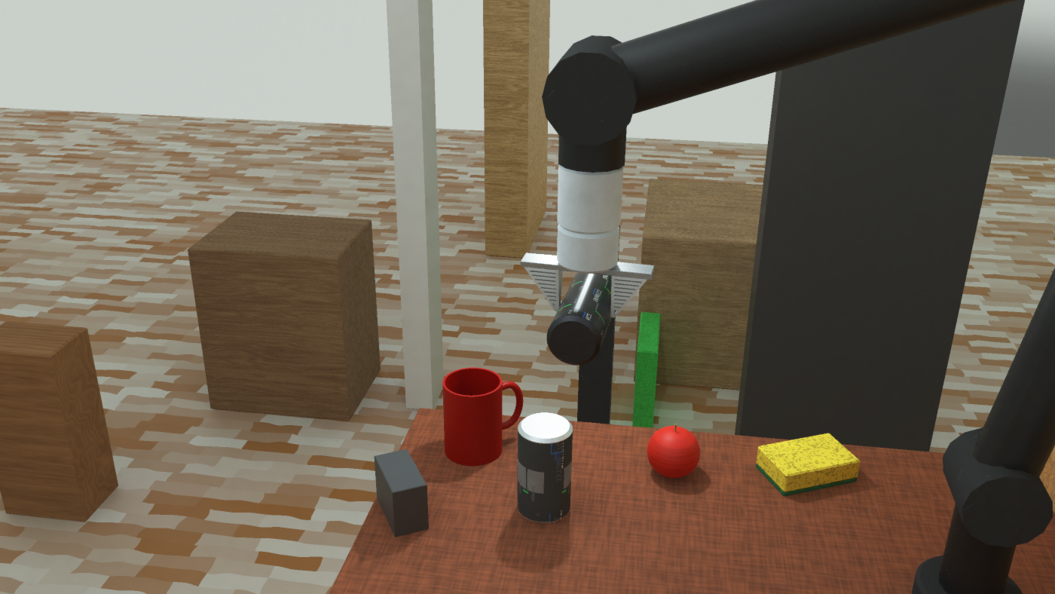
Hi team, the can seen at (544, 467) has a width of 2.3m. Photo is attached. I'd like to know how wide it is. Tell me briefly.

That 2.3m doesn't fit this picture. I'd estimate 0.063m.

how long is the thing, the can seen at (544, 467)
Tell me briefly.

Maybe 0.133m.

